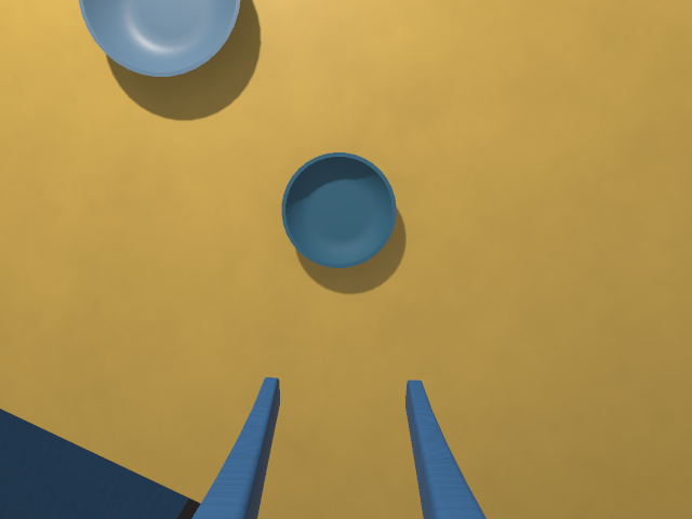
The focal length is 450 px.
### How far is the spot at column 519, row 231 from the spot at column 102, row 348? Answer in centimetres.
About 34.5cm.

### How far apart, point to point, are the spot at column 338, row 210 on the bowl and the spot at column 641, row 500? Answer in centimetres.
About 33.4cm.

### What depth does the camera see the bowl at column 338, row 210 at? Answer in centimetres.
About 33.9cm.

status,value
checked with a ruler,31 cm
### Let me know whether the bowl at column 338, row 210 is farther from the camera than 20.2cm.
Yep.

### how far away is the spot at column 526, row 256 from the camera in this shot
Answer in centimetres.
About 31.1cm.

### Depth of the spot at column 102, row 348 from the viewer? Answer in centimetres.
About 33.4cm.

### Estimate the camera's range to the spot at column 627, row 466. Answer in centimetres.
About 32.5cm.

